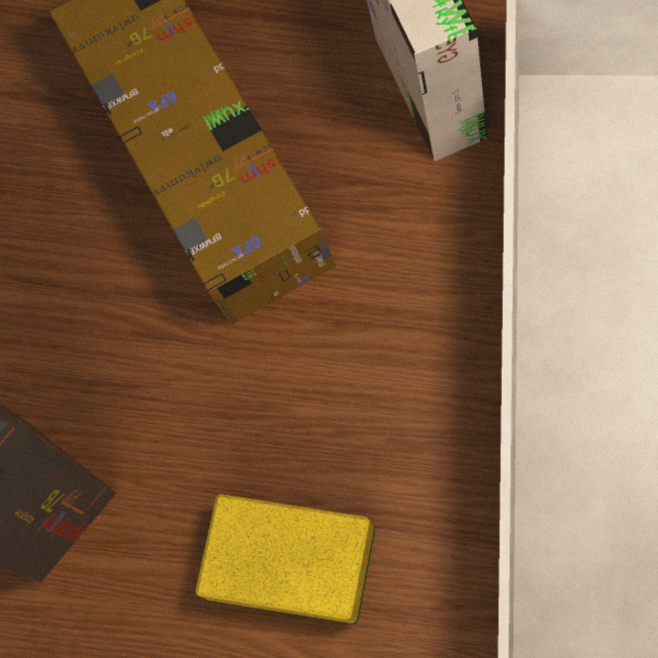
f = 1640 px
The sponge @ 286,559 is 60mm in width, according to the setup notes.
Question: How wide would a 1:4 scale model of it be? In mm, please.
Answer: 15

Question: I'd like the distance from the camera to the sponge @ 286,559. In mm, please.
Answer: 931

